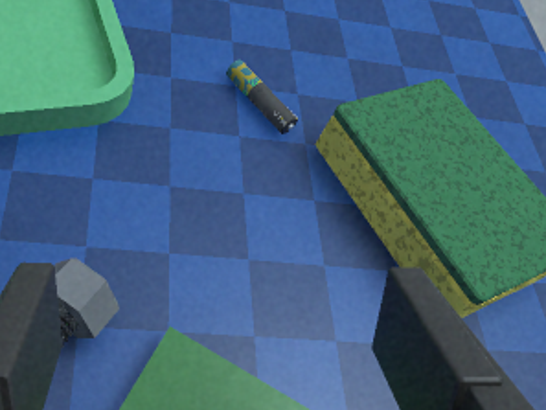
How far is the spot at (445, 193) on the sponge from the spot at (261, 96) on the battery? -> 9.5 cm
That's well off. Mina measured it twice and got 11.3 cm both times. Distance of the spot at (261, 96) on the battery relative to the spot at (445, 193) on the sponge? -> 11.3 cm
